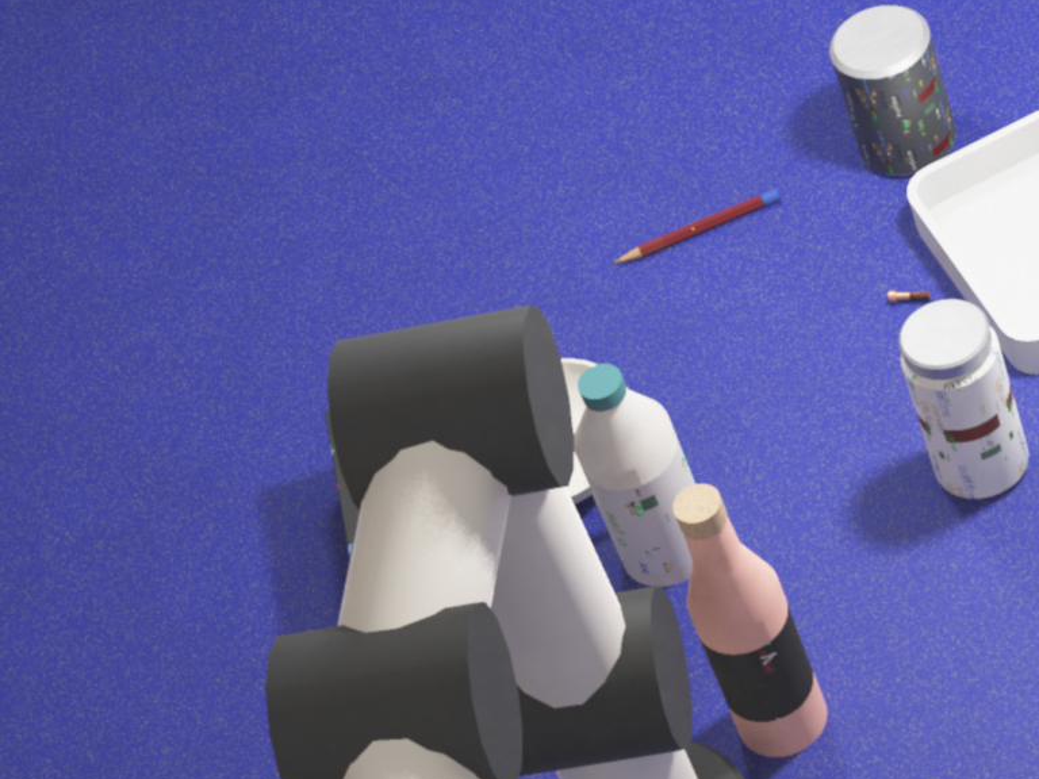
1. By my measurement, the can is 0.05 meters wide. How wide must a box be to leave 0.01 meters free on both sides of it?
That would be 0.07 meters.
